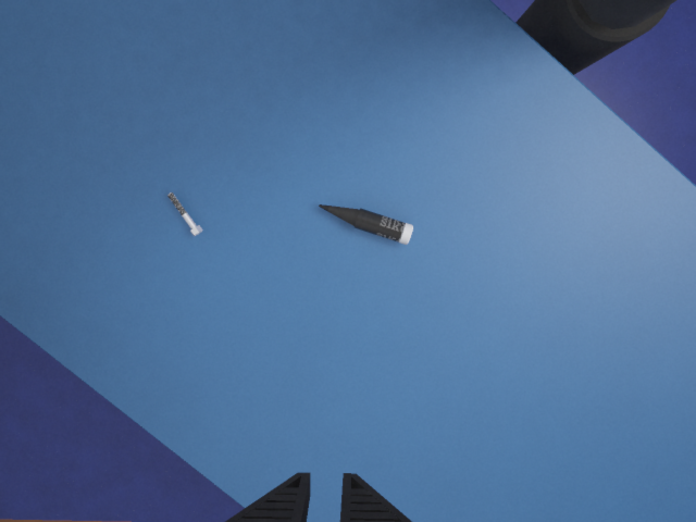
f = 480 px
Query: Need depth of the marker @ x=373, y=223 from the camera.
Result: 424mm.
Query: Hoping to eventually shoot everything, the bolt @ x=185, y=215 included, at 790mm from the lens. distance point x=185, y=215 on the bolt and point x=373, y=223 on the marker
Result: 174mm.
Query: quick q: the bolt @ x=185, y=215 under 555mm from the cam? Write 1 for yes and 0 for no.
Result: 1
